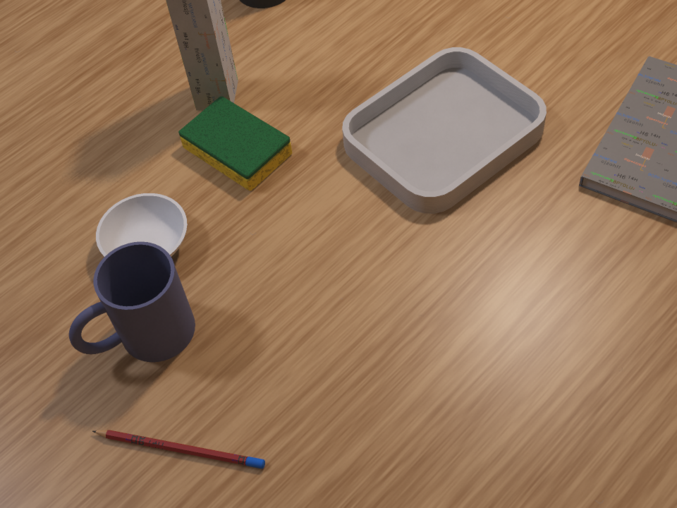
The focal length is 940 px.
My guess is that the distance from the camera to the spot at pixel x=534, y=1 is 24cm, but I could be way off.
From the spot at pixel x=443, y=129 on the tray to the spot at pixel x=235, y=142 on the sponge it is 21cm.
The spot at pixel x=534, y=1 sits 105cm from the camera.
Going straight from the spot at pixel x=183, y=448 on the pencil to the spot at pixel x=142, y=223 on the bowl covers 24cm.
